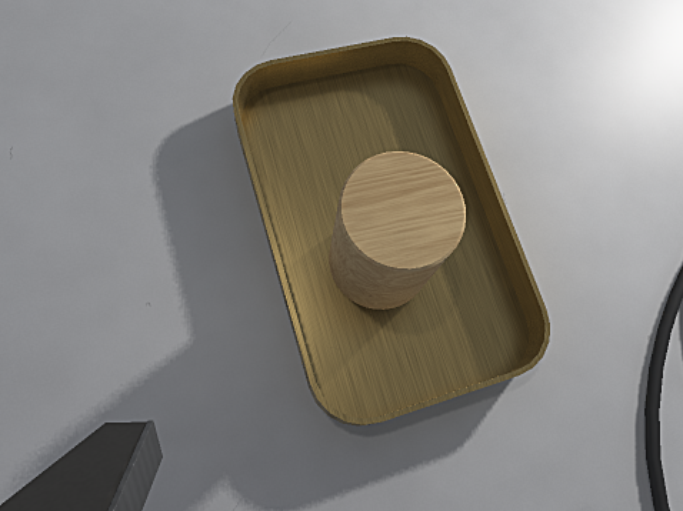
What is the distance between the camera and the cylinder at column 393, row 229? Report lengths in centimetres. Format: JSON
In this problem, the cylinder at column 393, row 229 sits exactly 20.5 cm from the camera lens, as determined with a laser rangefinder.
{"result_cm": 20.5}
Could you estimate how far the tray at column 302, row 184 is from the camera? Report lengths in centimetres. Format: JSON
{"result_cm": 27.6}
